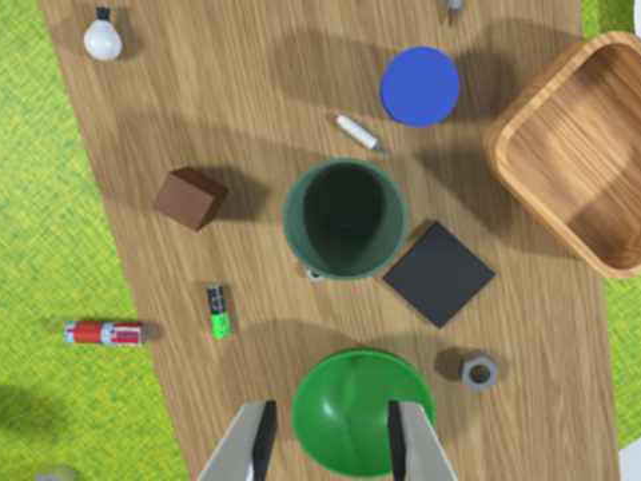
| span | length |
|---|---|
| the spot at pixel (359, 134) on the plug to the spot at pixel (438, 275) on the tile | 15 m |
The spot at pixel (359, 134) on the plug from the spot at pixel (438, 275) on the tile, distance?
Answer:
15 m can't be right. It looks like about 14.6 cm.
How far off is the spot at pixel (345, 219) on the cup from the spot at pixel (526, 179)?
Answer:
16.4 cm
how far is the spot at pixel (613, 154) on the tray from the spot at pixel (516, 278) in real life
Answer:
13.7 cm
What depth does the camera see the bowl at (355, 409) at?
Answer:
50 cm
